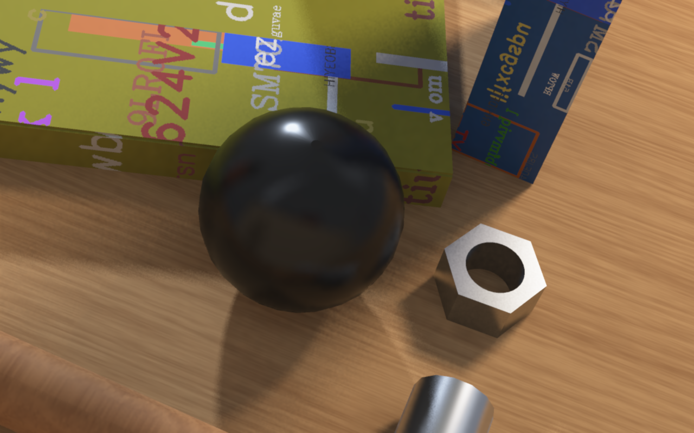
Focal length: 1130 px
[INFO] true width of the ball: 6 cm.
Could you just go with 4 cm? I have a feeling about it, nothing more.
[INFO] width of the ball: 6 cm.
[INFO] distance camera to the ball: 33 cm.
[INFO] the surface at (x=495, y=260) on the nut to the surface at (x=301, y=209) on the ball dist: 10 cm.
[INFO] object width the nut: 4 cm.
